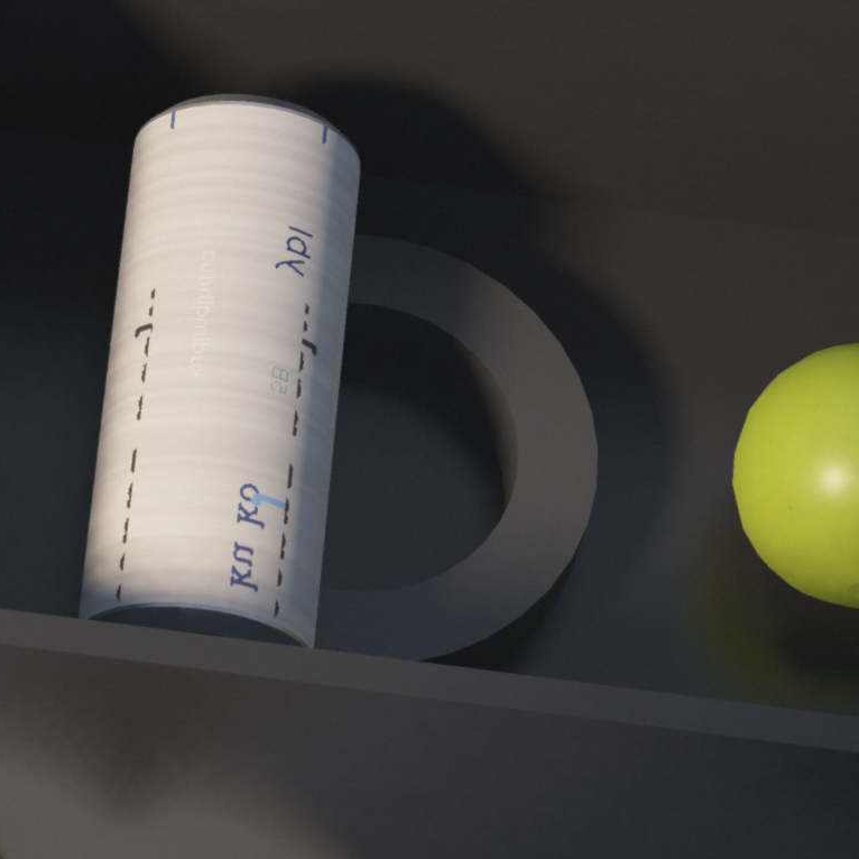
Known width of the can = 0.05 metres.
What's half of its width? 0.025 metres.
